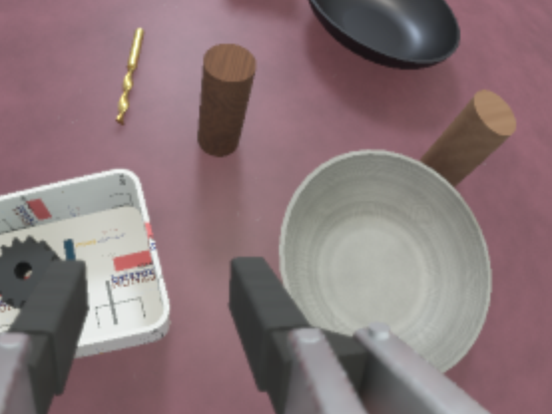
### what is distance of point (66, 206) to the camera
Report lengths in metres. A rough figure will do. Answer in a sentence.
It's roughly 0.25m from the lens.

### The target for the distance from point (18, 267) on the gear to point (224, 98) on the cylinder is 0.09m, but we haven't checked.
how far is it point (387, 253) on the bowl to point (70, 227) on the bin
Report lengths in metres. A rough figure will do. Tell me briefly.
About 0.22m.

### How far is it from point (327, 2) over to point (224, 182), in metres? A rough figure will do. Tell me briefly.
Straight line: 0.23m.

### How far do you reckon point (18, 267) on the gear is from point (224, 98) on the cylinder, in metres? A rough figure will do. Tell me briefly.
Around 0.16m, point to point.

